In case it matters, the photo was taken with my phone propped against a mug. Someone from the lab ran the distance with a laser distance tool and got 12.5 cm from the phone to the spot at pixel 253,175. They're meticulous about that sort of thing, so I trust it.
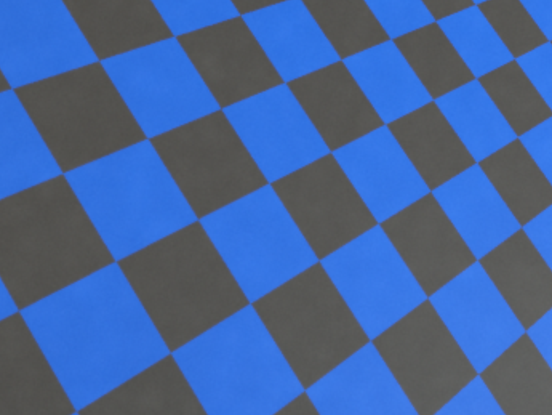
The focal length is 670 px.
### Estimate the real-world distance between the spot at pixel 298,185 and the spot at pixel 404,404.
Straight line: 4.4 cm.

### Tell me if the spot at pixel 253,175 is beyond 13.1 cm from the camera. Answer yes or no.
no

